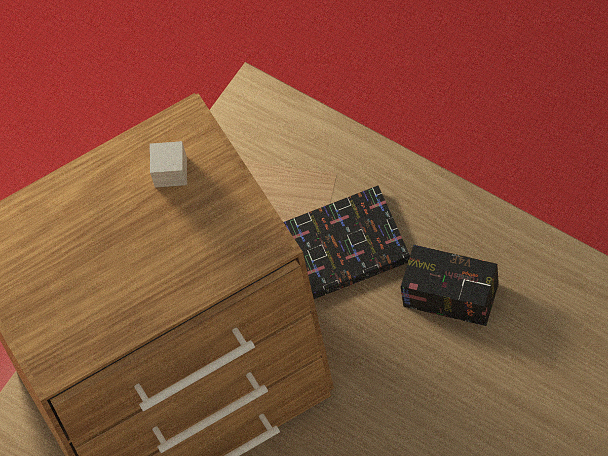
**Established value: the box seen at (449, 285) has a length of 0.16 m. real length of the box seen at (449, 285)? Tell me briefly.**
It's 0.16 m, as stated.

